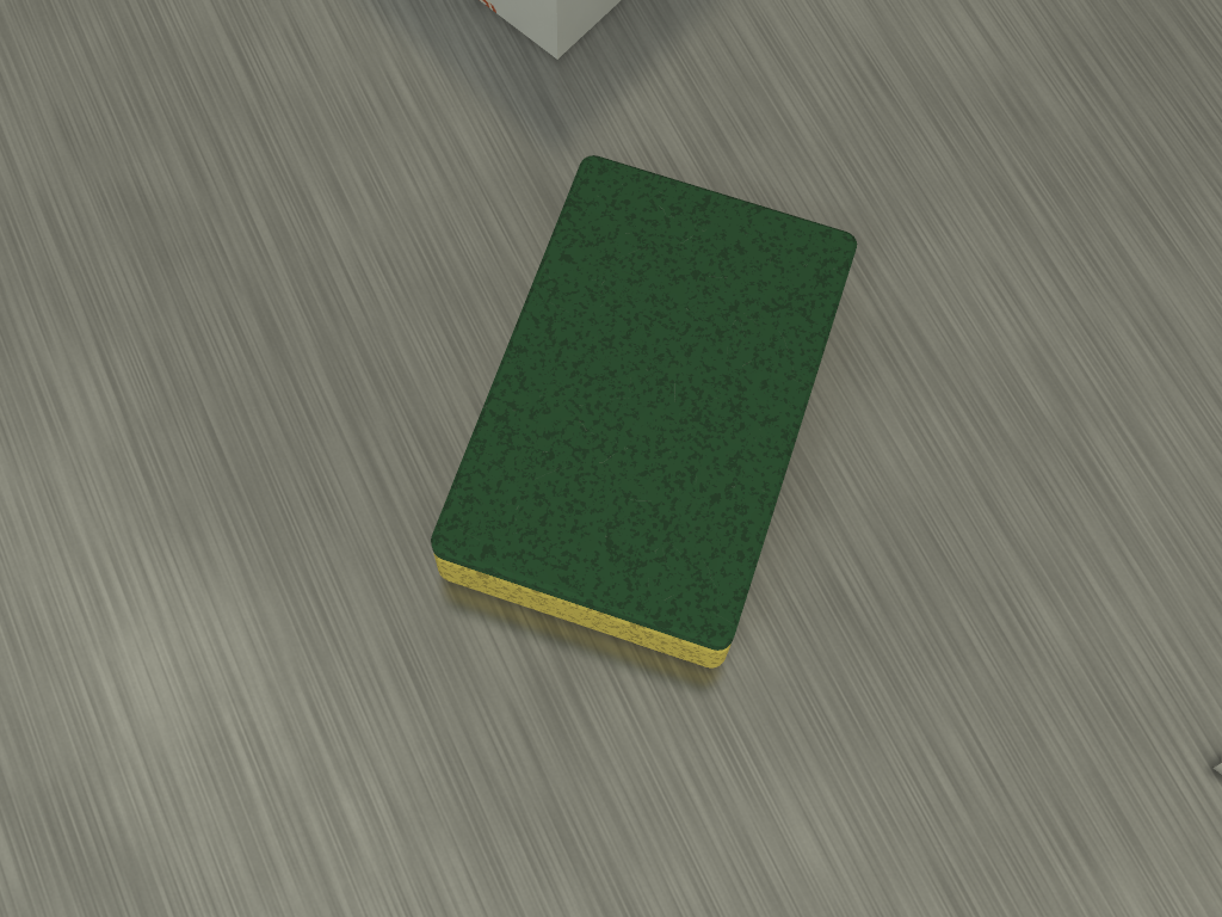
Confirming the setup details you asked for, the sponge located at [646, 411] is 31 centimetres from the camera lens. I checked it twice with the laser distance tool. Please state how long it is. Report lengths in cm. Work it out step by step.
Depth = 31.0 cm, as given
Endpoints: (571, 621), (714, 191)
Size in the image = sqrt((714 - 571)^2 + (621 - 191)^2) = 453 px
Focal length: about 1540 px
Real size = depth * size in the image / focal length = 31.0 * 453 / 1540 = 9.1 cm
